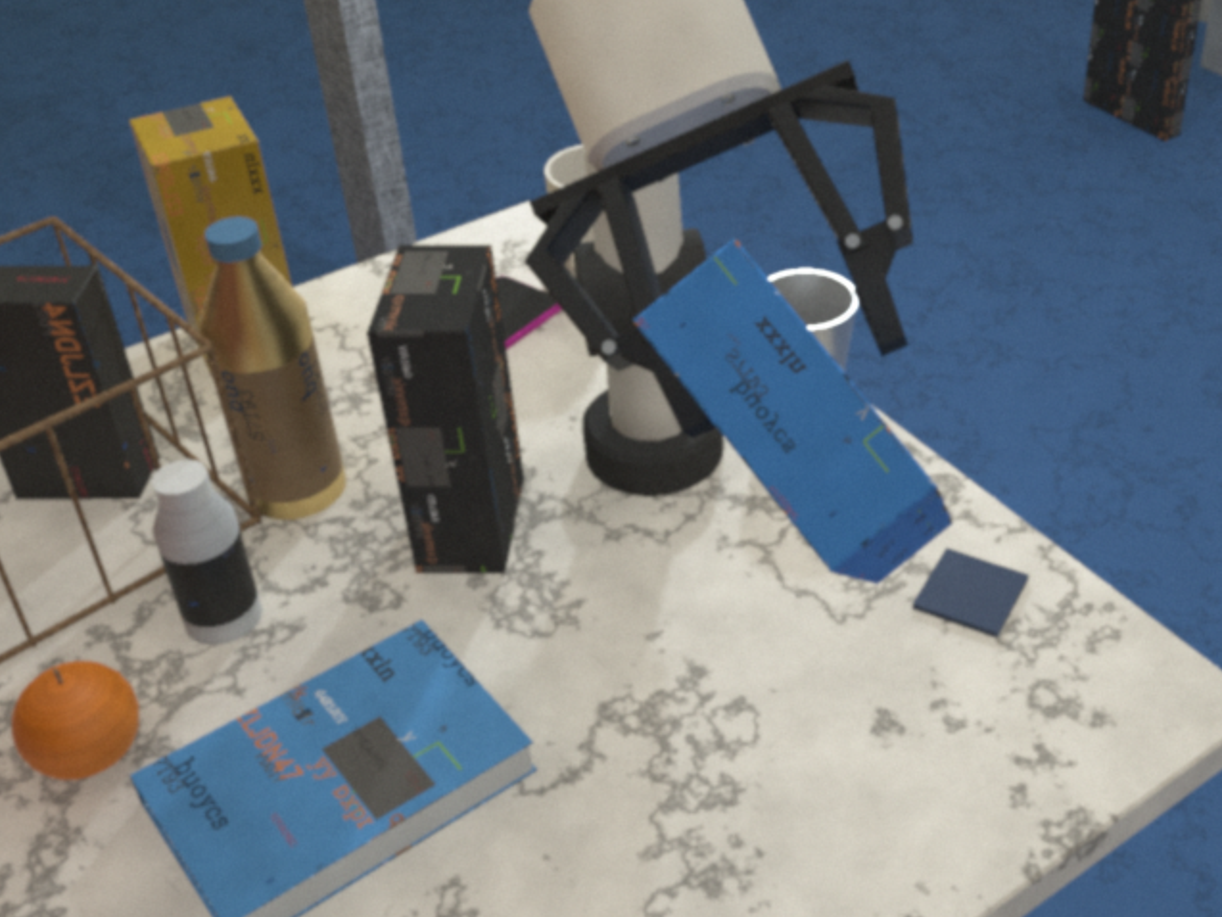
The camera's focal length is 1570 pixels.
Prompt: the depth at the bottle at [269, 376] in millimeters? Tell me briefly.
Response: Around 960 mm.

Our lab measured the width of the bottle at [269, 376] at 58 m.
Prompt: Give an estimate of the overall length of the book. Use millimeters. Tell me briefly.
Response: Maybe 176 mm.

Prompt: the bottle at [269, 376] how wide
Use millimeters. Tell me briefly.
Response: It looks closer to 58 mm, so I'd double-check that 58 m.

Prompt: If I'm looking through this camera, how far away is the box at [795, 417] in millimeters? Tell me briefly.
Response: That's 427 mm.

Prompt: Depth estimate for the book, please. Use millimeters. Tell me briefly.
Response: The camera is 829 mm from the book.

